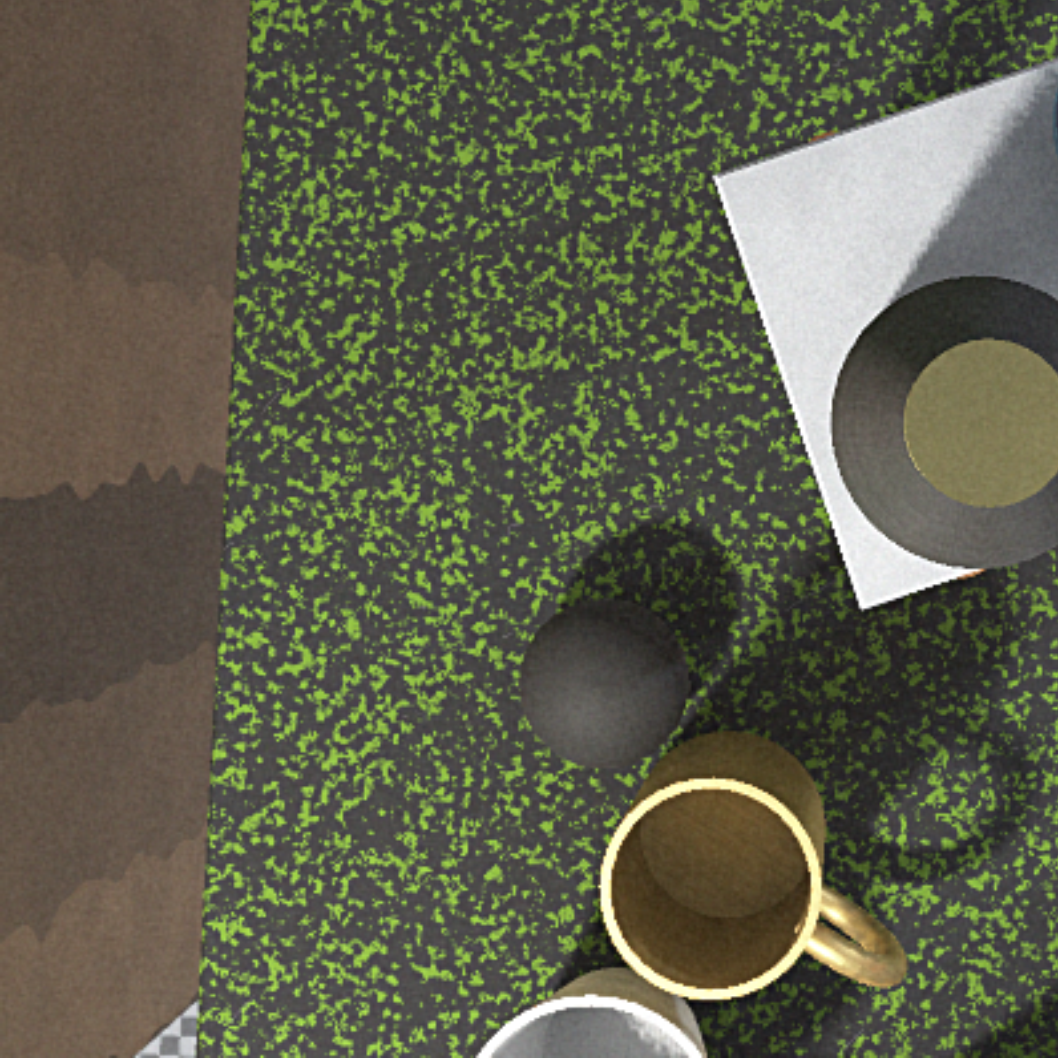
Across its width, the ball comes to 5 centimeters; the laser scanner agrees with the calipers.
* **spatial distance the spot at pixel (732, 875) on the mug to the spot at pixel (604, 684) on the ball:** 9 centimeters
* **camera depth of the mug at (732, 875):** 79 centimeters
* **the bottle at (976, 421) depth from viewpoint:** 41 centimeters
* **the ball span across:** 5 centimeters
